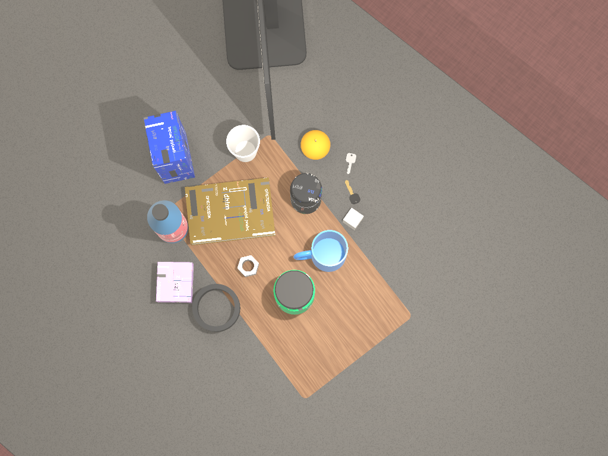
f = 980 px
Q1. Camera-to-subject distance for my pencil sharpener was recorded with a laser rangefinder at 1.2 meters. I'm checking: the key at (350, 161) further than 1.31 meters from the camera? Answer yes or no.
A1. Yes.

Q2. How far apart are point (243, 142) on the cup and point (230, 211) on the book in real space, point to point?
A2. Straight line: 0.15 meters.

